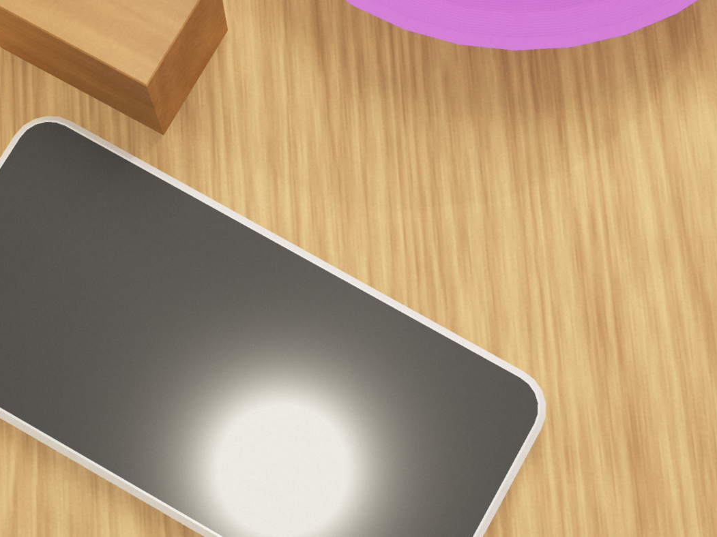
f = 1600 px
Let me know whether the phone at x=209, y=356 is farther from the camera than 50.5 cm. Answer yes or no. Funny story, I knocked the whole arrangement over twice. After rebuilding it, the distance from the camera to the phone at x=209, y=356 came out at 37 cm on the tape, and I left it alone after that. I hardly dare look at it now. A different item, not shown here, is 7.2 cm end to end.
no
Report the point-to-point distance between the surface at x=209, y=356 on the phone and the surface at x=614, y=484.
I get 9.9 cm.
